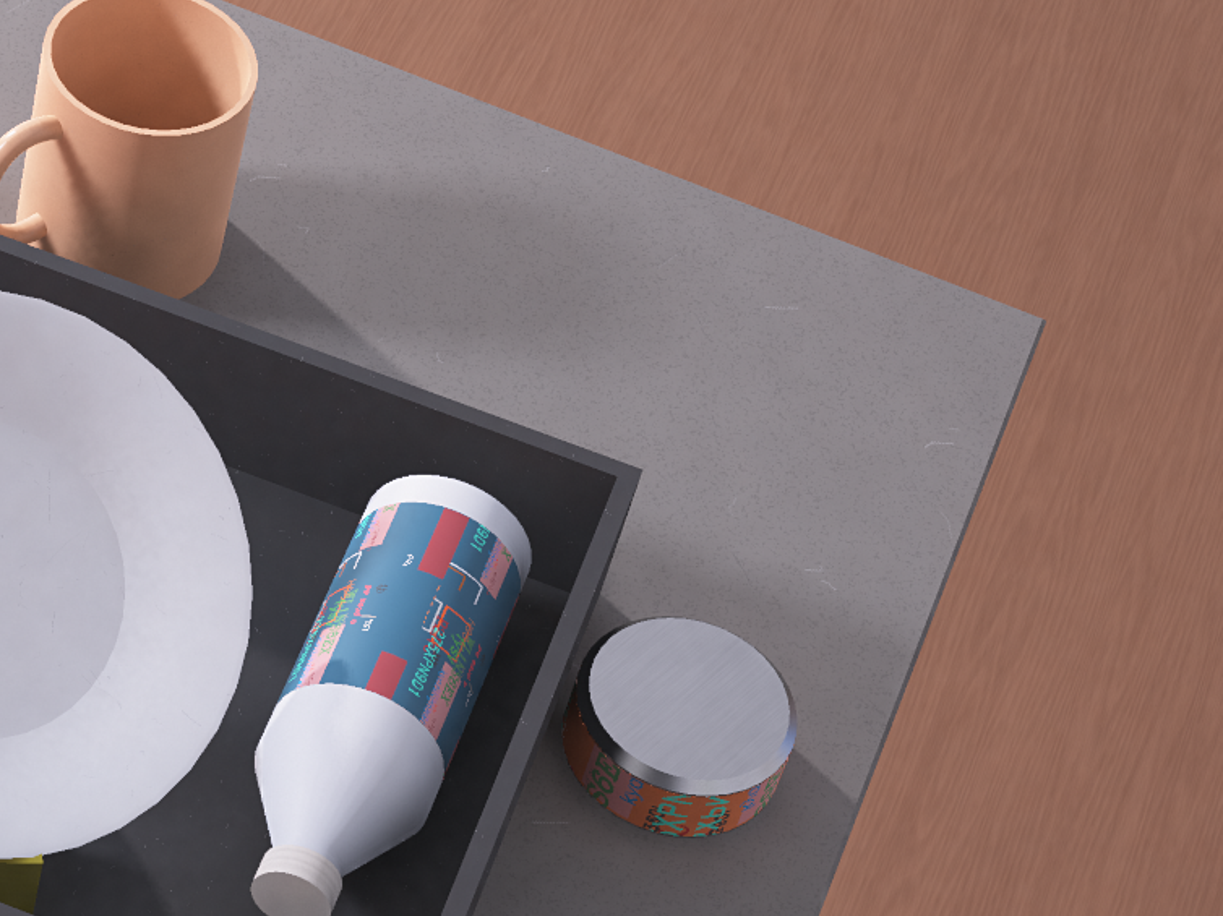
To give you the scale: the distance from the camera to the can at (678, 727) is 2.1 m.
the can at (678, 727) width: 0.11 m
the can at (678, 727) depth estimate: 2.1 m
